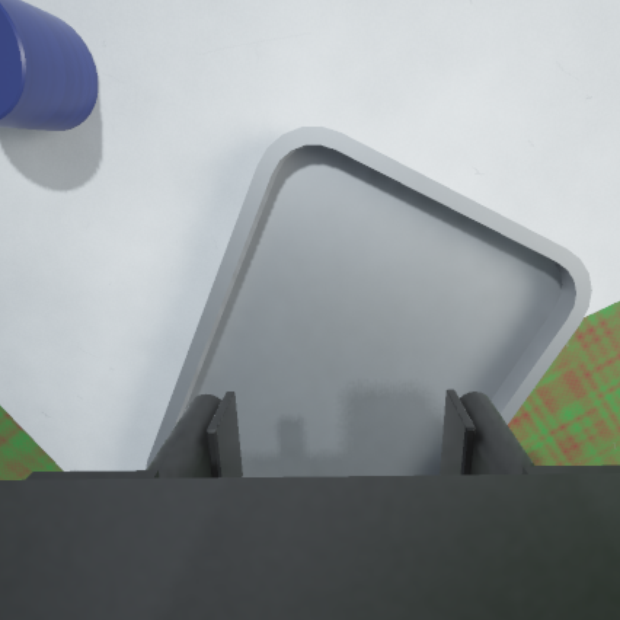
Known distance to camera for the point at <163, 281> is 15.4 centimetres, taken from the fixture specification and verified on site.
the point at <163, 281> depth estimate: 15.4 centimetres
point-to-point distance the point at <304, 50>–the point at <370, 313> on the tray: 7.9 centimetres
